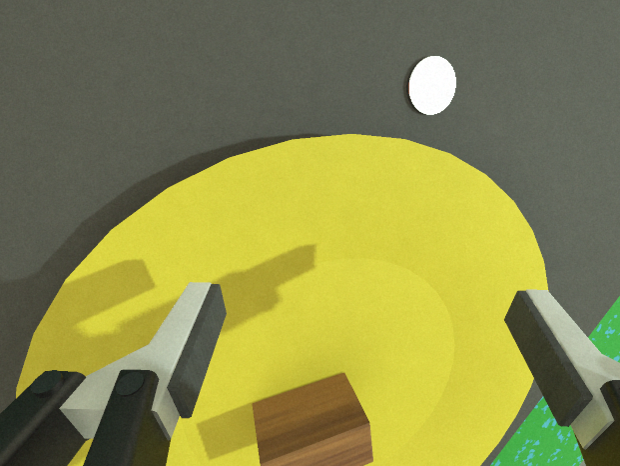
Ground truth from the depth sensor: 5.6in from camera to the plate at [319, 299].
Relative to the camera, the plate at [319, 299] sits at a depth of 5.6in.
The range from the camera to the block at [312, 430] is 5.2in.
